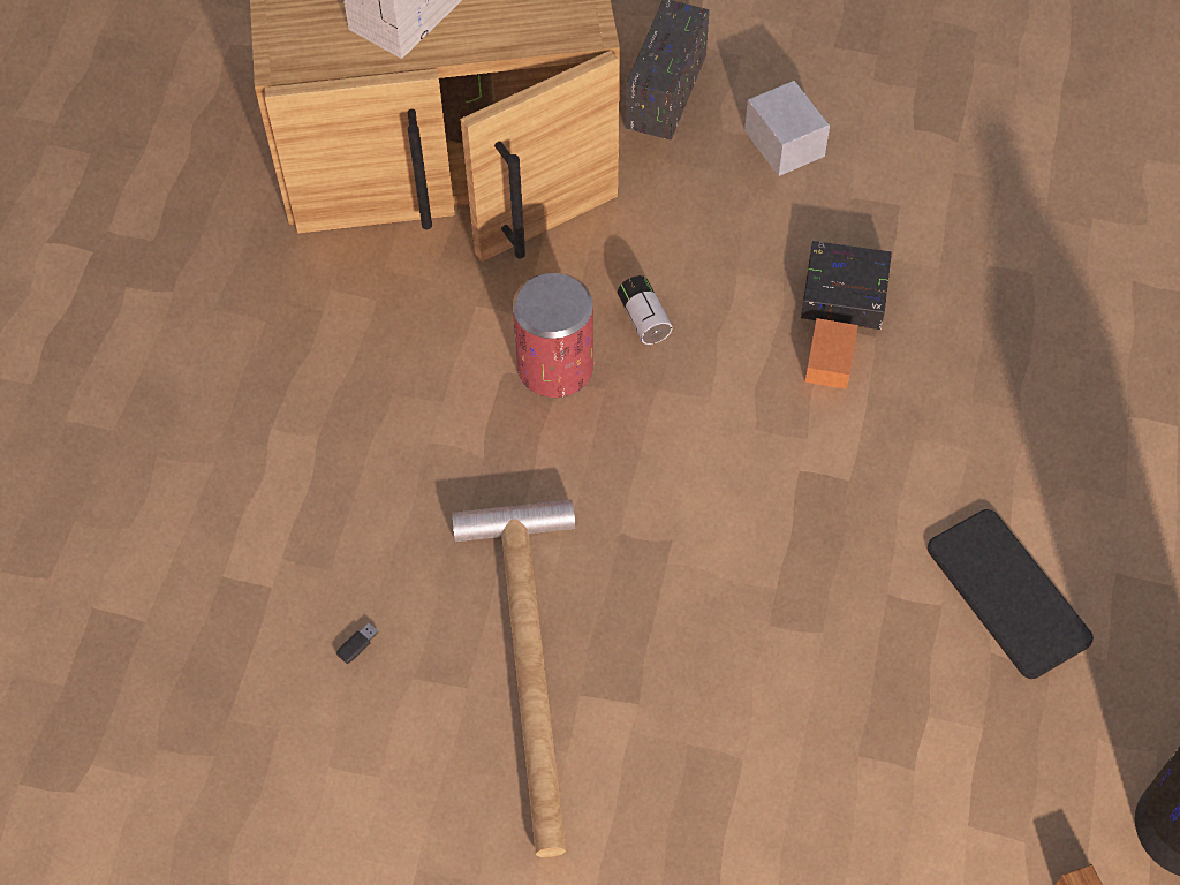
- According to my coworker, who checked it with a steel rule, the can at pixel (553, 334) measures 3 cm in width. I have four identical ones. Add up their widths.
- 12 cm
